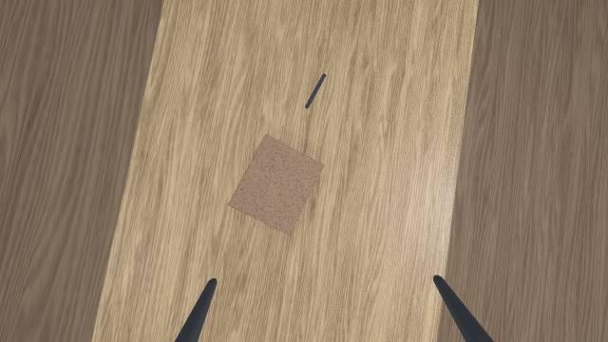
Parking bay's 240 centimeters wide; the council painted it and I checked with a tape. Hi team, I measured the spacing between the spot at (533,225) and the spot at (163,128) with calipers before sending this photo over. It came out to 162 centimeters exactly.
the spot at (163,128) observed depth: 40 centimeters
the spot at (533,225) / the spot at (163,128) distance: 162 centimeters
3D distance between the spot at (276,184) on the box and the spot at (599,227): 182 centimeters
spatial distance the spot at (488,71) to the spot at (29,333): 209 centimeters
